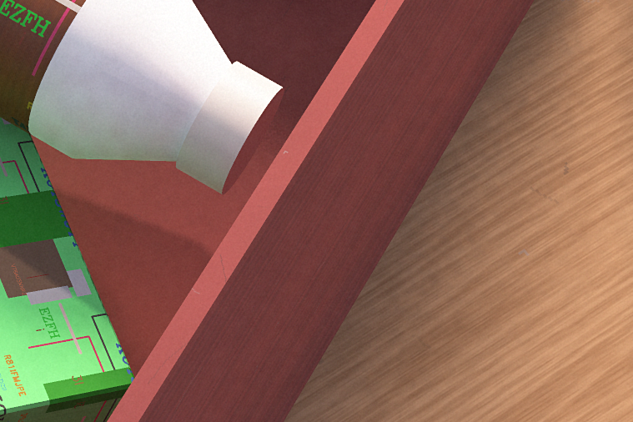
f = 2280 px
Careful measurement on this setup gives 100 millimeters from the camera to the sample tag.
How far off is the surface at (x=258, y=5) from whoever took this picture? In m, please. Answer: About 0.636 m.
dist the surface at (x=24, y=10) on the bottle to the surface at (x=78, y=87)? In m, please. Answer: About 0.022 m.
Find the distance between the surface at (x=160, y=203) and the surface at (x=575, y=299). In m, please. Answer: About 0.112 m.
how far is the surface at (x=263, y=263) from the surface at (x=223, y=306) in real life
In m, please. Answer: About 0.02 m.
